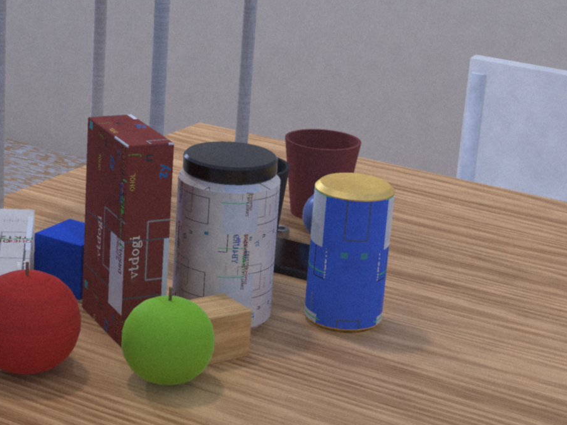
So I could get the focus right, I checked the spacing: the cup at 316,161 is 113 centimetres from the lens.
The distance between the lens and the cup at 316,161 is 113 centimetres.
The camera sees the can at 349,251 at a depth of 92 centimetres.
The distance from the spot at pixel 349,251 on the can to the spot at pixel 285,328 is 7 centimetres.
